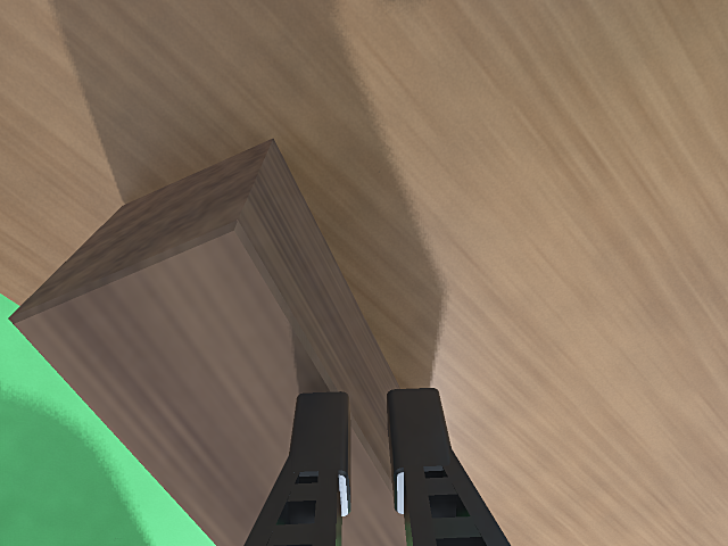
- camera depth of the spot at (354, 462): 11 centimetres.
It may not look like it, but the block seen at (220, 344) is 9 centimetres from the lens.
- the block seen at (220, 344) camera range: 9 centimetres.
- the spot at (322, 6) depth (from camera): 11 centimetres.
